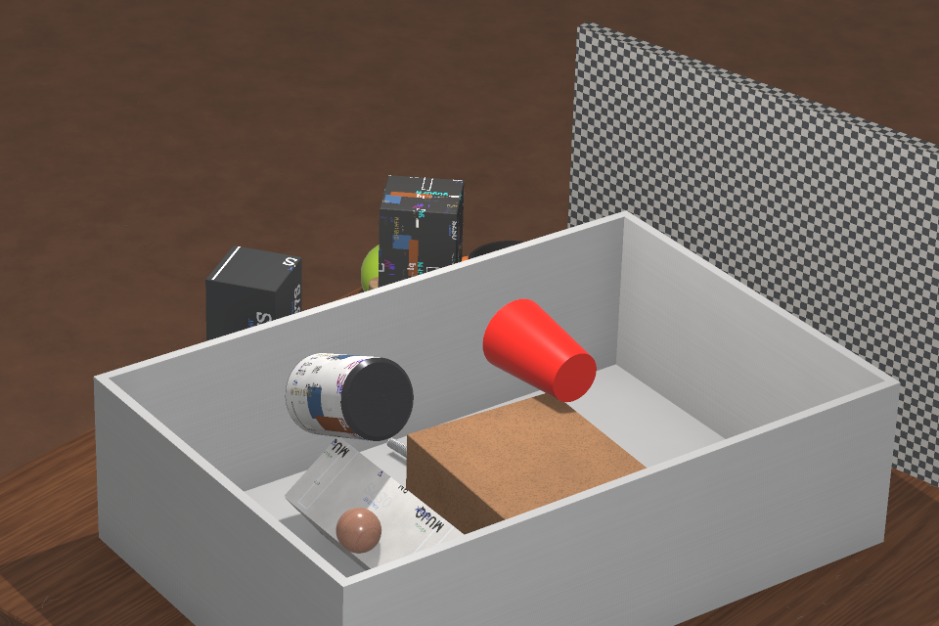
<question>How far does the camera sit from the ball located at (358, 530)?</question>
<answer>2.81 meters</answer>
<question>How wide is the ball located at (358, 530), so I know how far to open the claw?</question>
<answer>0.04 meters</answer>
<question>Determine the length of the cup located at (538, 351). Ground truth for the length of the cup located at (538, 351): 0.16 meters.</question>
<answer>0.16 meters</answer>
